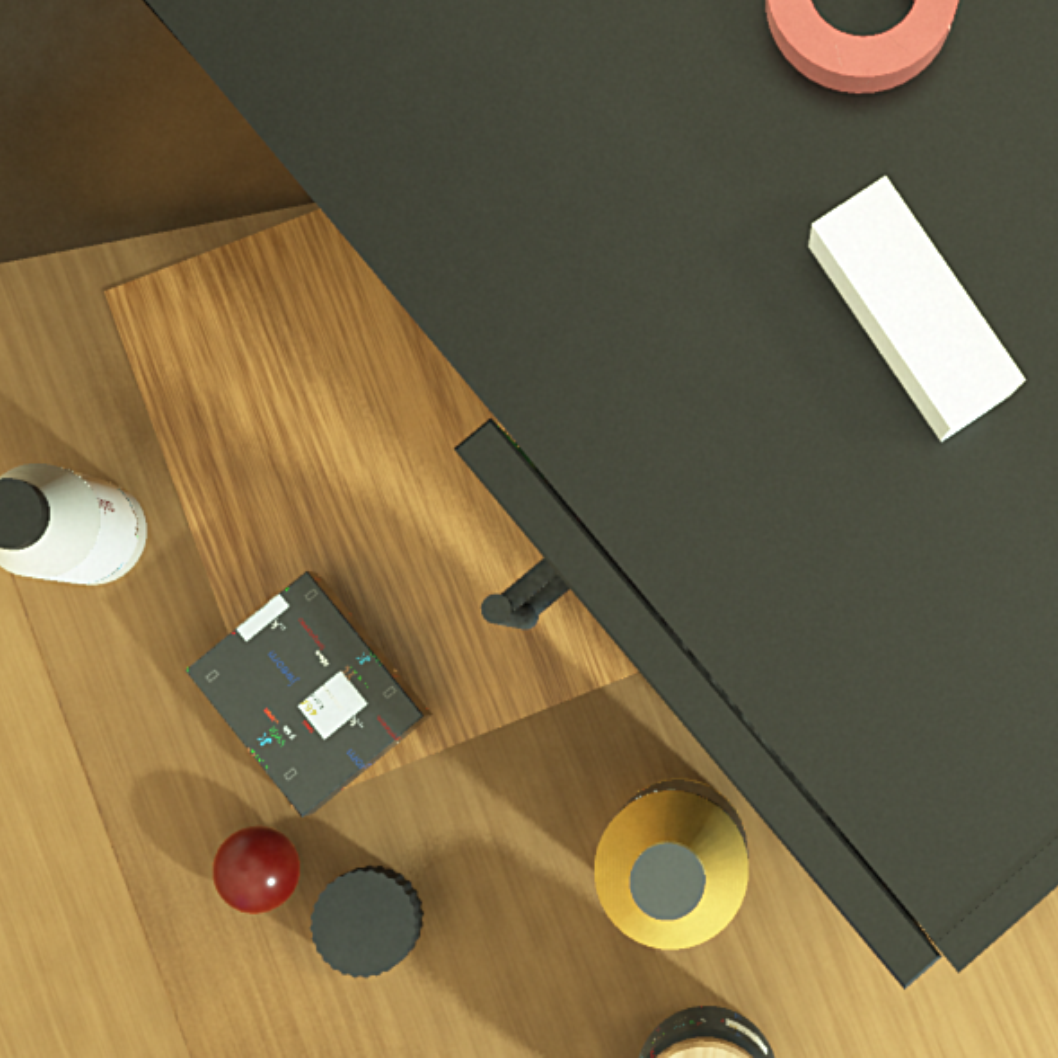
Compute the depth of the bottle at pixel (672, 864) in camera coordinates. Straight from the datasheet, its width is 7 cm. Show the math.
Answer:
Actual size = 7.0 cm (as stated)
Opposite edges: (595, 864), (748, 864)
Size in pixels = 748 - 595 = 153 px
Focal length ~ 2310 px
Depth = focal length * actual size / size in pixels = 2310 * 7.0 / 153 = 105.7 cm
